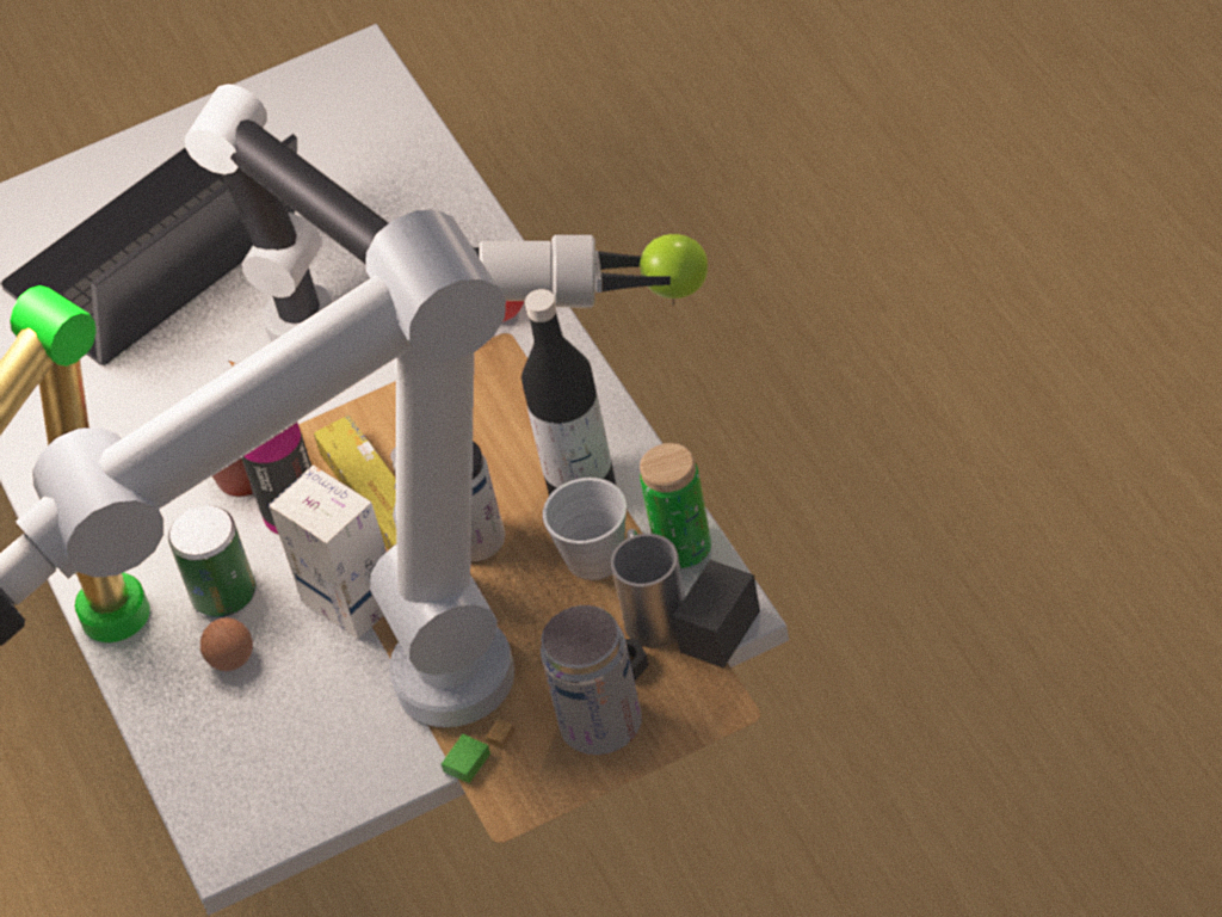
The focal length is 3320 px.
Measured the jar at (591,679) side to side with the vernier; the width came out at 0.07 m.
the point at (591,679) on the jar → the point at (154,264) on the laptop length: 0.69 m
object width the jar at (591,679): 0.07 m
